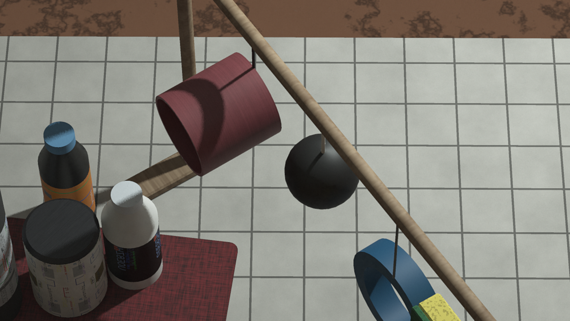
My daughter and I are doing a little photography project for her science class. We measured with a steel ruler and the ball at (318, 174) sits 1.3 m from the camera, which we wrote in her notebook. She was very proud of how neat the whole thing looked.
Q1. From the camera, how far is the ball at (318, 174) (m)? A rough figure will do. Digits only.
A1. 1.3

